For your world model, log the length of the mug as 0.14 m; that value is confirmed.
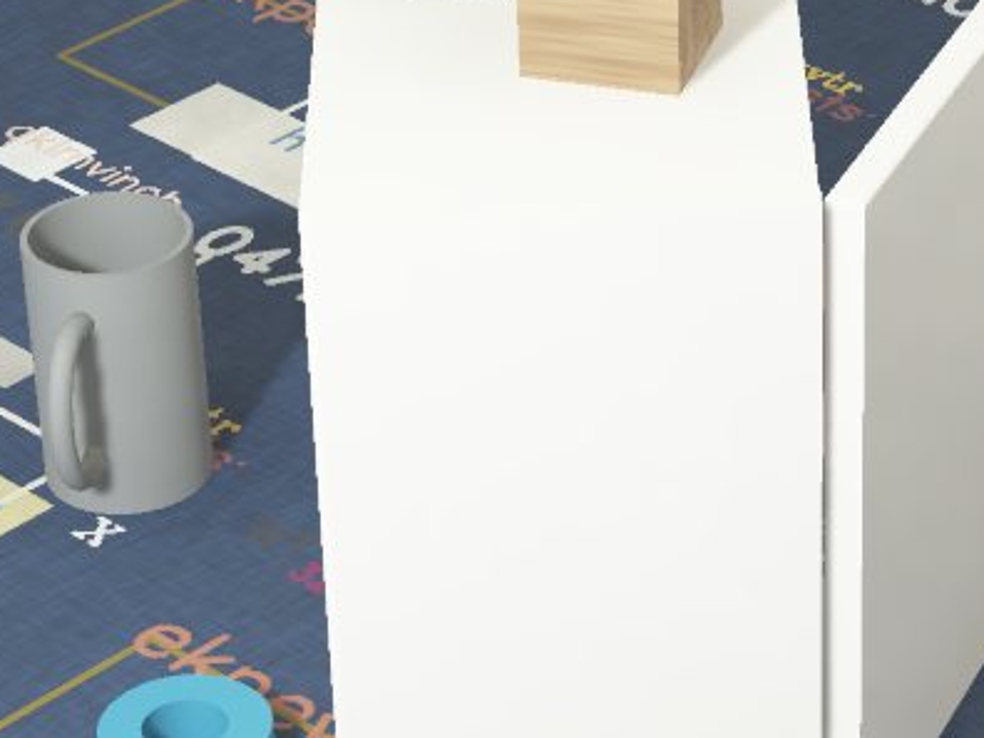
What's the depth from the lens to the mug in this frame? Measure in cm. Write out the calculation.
True size ≈ 14.0 cm (given)
Opposite edges: (101, 192), (134, 513)
Apparent size = √((134 − 101)² + (513 − 192)²) = 323 px
Focal length ≈ 4350 px
Distance from the camera = focal length × true size / apparent size = 4350 × 14.0 / 323 = 188.5 cm
